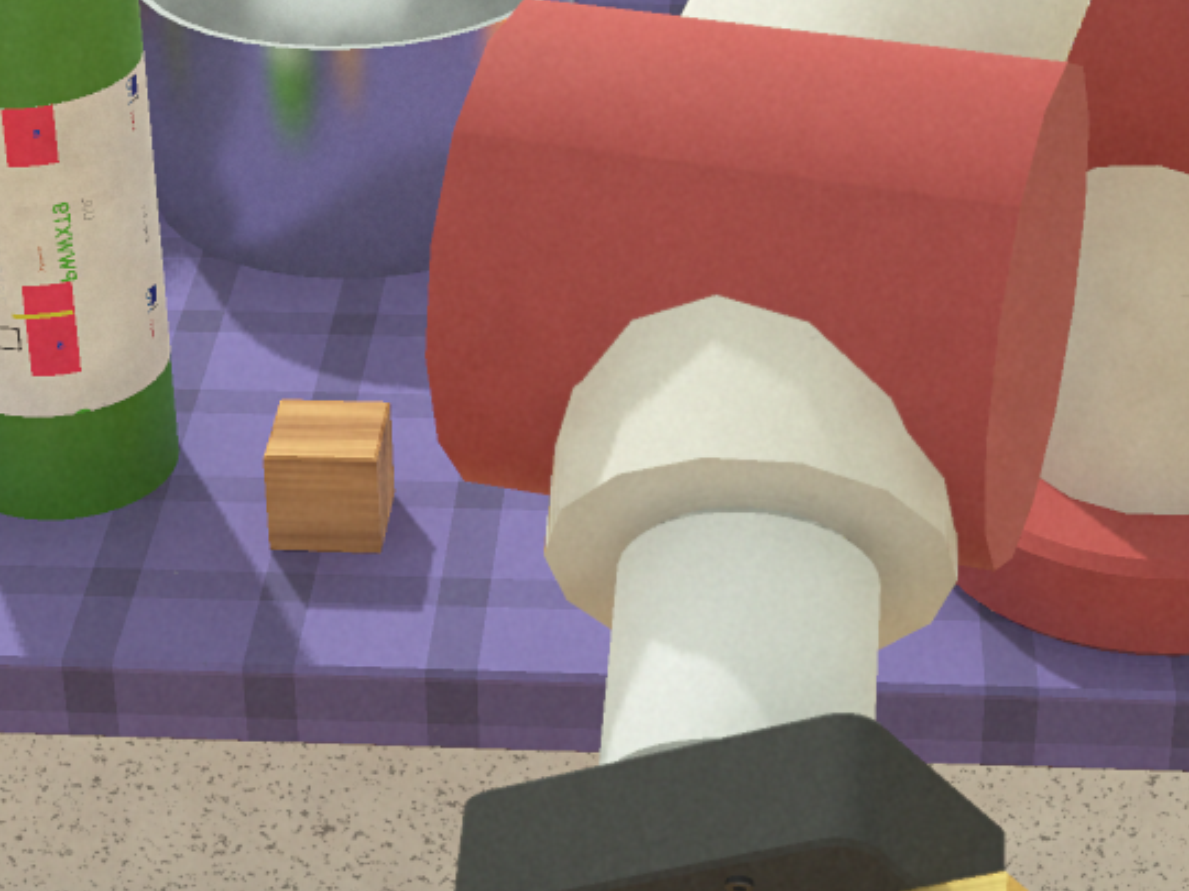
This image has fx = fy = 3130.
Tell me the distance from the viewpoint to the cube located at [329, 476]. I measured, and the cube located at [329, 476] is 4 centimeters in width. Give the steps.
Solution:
Actual size ≈ 4.0 cm (as stated)
Edges: (265, 477), (393, 477)
Apparent size = 393 - 265 = 128 px
Depth = focal length · actual size / apparent size = 3130 · 4.0 / 128 = 97.8 cm
